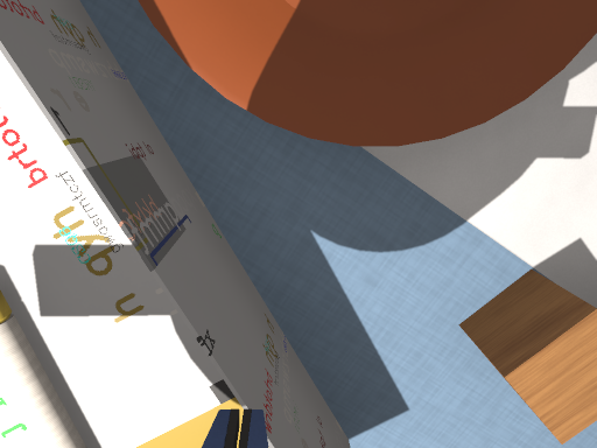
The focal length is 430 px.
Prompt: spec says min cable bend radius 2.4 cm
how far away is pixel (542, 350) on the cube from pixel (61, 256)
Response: 16.4 cm.

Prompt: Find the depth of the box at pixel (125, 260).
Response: 10.4 cm.

